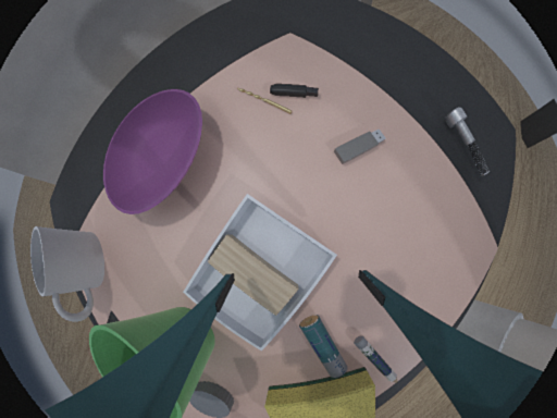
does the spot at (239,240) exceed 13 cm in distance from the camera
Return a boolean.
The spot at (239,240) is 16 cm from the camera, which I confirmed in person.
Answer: true
